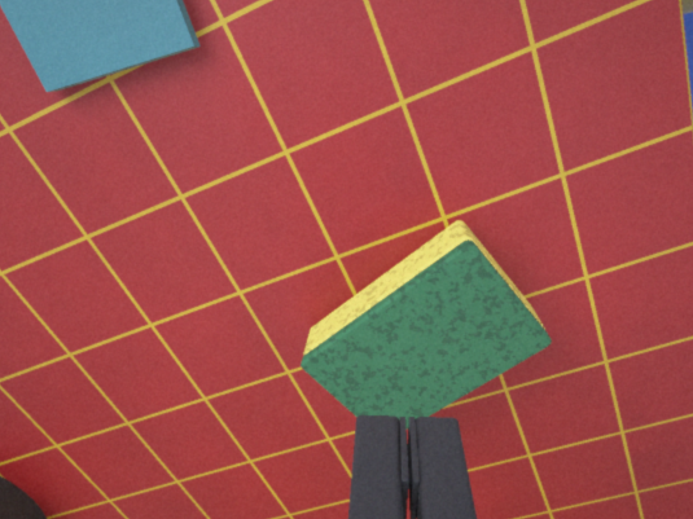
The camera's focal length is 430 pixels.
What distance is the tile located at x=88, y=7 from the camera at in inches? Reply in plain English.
The z-distance from the camera to the tile located at x=88, y=7 is 5.8 in.
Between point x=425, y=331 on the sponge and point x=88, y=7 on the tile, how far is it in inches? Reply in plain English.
A straight line from point x=88, y=7 on the tile to point x=425, y=331 on the sponge would be 6.4 in long.
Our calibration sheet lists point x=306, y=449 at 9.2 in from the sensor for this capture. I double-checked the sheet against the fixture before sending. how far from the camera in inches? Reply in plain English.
The distance between the lens and point x=306, y=449 is 9.2 in.
